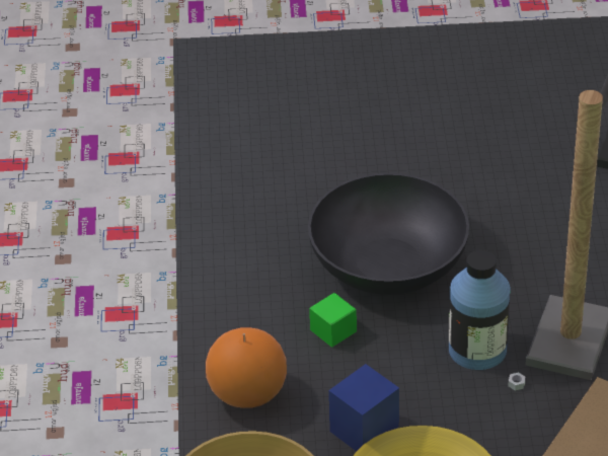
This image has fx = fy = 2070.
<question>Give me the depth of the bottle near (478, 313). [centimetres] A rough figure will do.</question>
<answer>211</answer>
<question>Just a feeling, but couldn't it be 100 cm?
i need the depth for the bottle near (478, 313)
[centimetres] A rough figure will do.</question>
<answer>211</answer>
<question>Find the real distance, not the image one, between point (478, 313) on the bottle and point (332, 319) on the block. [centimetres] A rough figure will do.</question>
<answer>16</answer>
